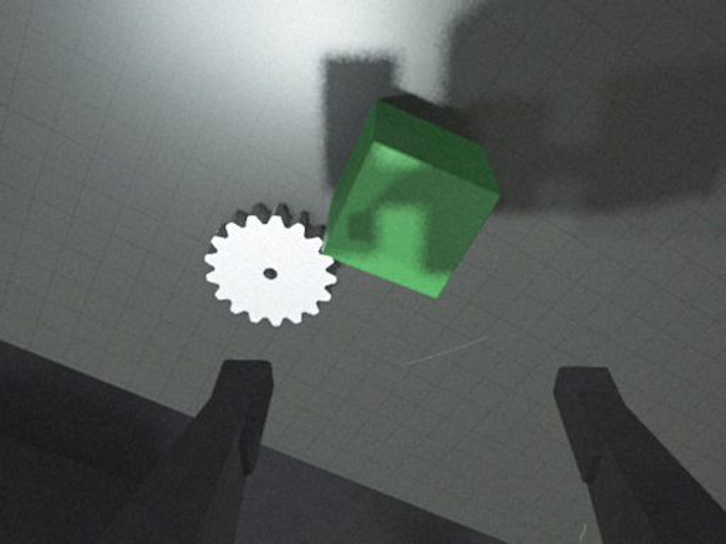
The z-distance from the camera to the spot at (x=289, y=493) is 1615 mm.
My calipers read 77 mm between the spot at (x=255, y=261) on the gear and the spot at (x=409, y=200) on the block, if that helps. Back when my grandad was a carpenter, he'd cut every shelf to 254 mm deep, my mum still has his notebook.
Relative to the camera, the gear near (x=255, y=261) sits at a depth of 223 mm.
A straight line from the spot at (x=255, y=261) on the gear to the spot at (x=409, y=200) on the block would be 77 mm long.
